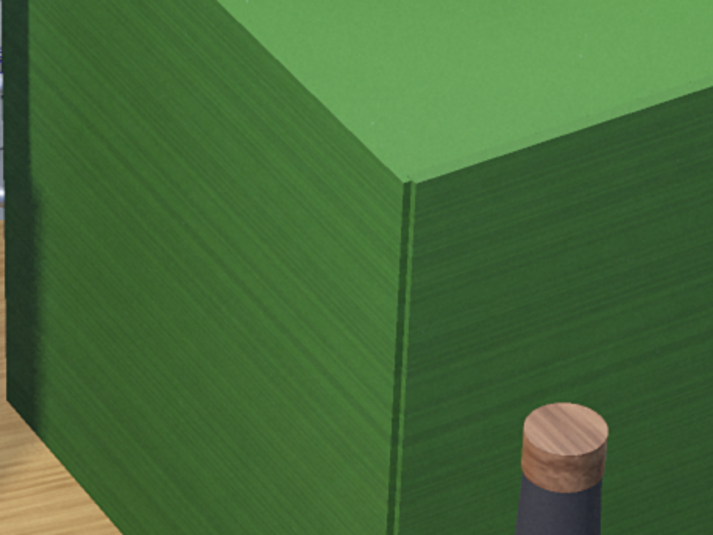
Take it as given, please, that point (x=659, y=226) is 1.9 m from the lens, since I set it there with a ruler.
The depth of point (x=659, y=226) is 1.9 m.
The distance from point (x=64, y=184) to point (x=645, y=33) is 0.3 m.
